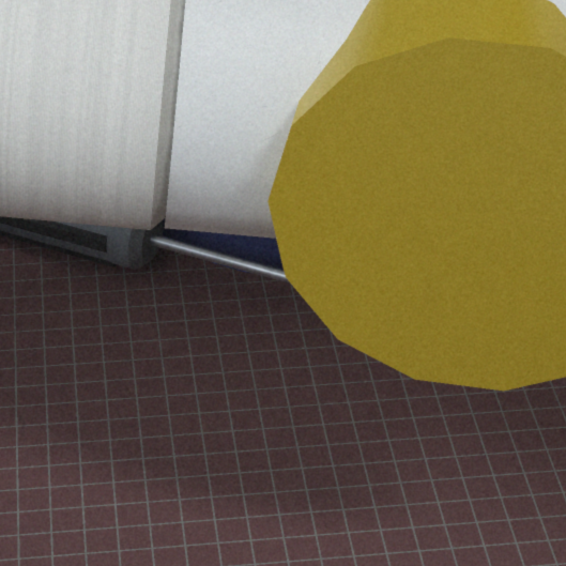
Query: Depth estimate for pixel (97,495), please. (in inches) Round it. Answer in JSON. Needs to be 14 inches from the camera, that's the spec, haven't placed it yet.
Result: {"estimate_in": 17}
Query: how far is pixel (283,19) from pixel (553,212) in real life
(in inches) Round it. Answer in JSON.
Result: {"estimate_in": 3}
